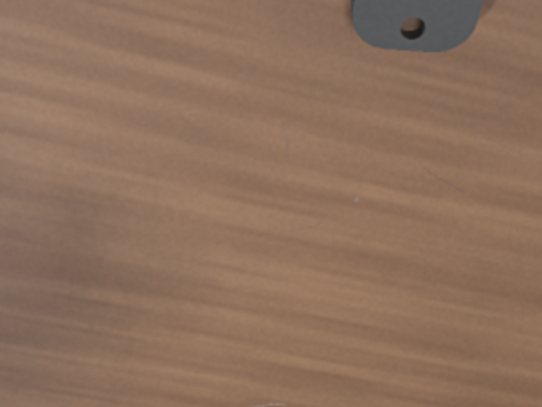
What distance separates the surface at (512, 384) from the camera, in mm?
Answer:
218mm
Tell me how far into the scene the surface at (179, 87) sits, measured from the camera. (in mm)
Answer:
169mm
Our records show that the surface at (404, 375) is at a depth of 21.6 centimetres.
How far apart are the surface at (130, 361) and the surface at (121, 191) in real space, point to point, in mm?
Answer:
45mm
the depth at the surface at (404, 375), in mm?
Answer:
216mm
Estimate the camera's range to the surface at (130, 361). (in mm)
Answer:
211mm
